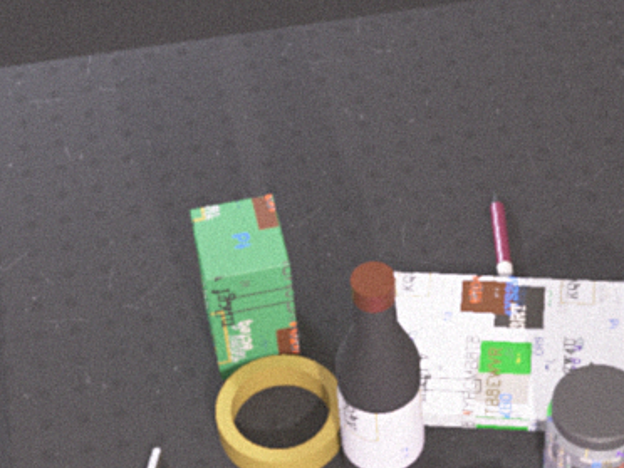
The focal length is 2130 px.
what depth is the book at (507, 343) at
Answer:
Approx. 1.65 m.
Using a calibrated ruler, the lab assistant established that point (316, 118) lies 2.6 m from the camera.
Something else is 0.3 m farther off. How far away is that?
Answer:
2.9 m.
